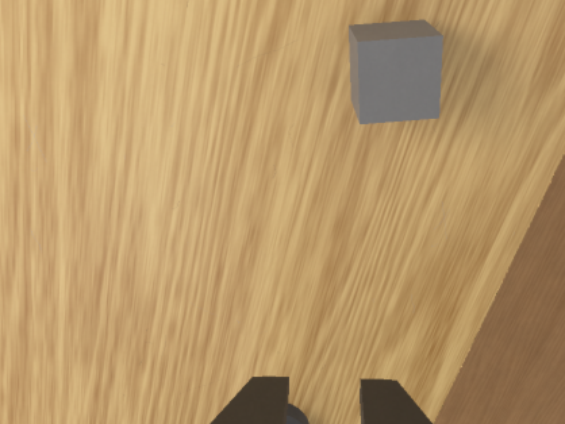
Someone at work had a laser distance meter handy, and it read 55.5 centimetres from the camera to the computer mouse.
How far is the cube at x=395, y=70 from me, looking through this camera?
About 37.4 centimetres from the camera.
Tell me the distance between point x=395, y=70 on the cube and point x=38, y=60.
24.5 centimetres
